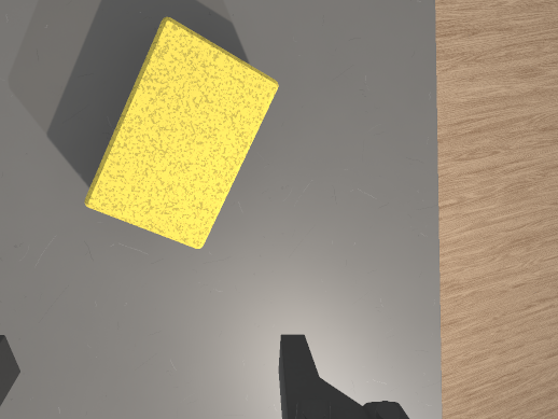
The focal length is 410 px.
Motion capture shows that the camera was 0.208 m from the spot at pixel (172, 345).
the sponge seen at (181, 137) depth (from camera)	0.159 m
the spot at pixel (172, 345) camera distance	0.208 m
